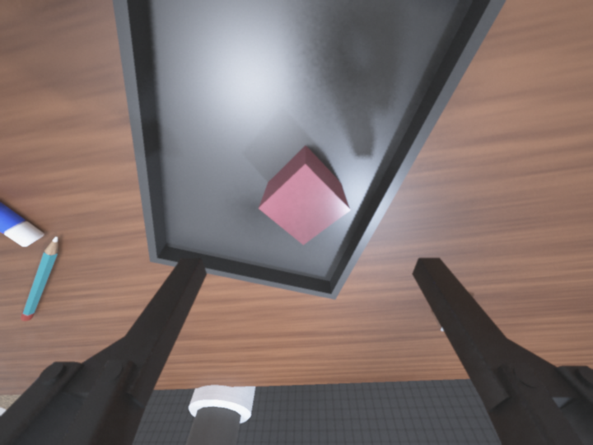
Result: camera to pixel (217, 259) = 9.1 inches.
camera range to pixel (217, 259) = 9.1 inches
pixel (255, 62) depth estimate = 5.5 inches
